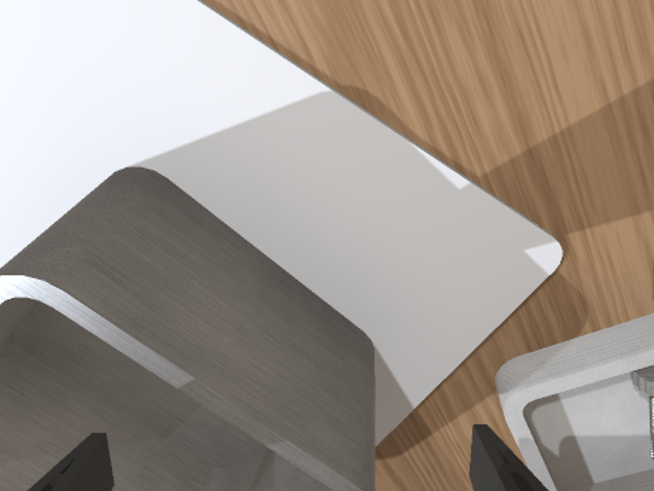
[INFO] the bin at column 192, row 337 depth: 5.3 inches.
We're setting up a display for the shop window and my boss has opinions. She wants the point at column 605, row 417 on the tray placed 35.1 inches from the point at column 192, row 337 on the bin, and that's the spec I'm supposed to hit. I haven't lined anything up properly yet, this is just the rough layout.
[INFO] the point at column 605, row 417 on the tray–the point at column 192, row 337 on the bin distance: 6.6 inches.
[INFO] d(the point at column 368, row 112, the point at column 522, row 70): 1.8 inches.
